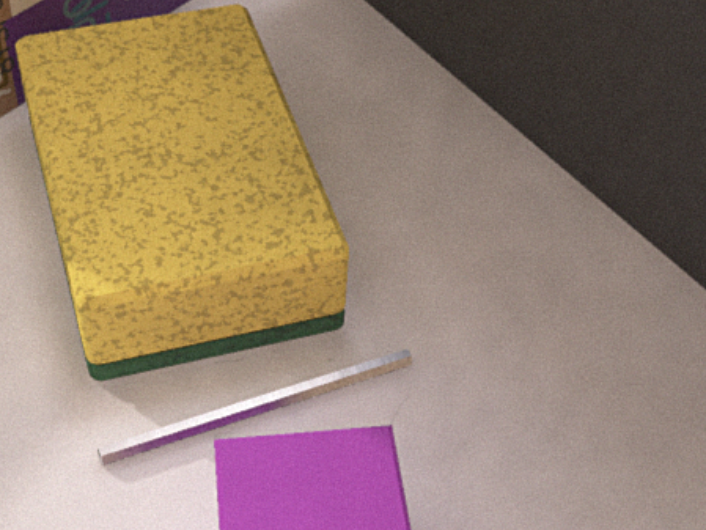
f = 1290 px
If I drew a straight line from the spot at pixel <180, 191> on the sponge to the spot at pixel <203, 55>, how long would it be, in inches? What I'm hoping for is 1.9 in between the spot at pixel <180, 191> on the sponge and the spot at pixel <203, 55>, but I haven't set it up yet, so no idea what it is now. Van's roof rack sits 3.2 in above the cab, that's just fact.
approximately 2.1 in

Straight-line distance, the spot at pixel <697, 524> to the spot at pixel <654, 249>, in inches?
approximately 3.4 in

